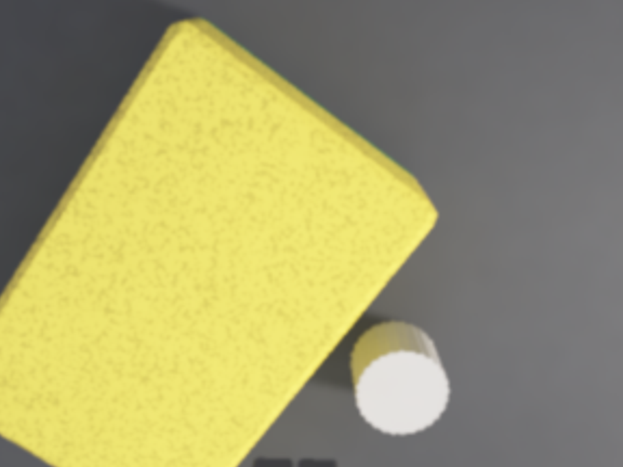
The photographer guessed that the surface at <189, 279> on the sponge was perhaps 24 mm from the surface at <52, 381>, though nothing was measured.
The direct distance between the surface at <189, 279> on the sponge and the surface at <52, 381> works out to 42 mm.
